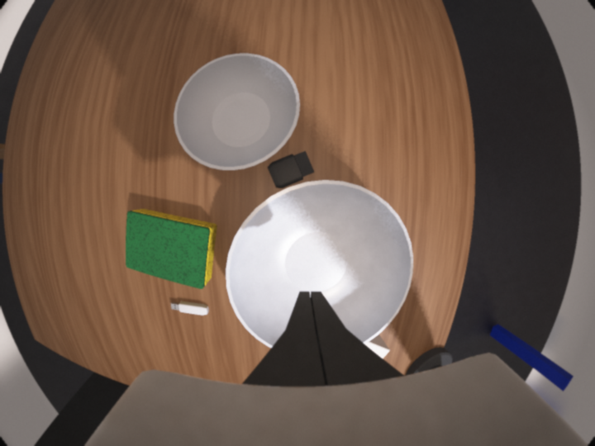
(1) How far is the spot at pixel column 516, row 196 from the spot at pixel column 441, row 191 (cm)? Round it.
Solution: Around 202 cm.
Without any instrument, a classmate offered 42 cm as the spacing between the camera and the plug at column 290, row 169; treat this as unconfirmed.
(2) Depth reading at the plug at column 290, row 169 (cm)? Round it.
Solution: Around 22 cm.
